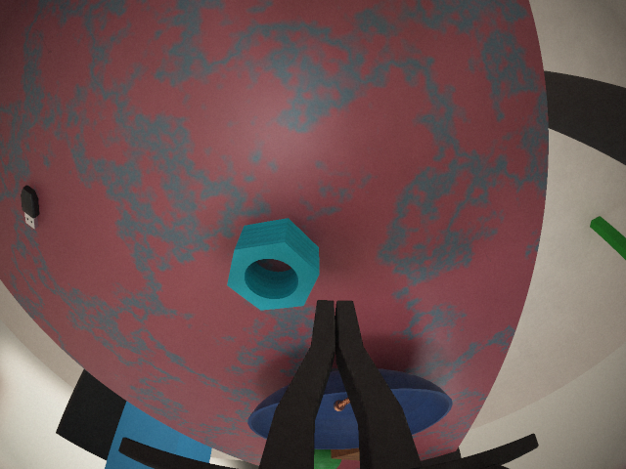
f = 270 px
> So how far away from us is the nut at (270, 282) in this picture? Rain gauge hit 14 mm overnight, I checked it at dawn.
I'd say 137 mm.
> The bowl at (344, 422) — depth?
It's 250 mm away.
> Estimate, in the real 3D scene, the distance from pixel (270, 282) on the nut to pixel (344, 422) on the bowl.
I'd say 222 mm.
